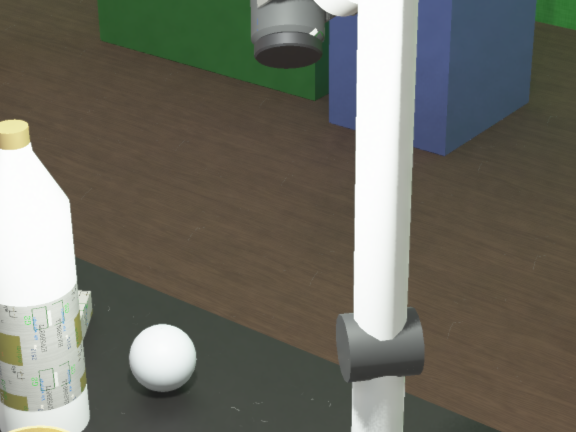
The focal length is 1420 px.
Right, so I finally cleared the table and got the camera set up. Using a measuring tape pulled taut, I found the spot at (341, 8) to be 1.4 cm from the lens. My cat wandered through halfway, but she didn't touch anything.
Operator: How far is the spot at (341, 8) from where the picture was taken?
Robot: Roughly 1.351 meters. The 1.4 cm figure must have the wrong number or unit.
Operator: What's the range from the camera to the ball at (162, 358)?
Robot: 1.375 meters, roughly.
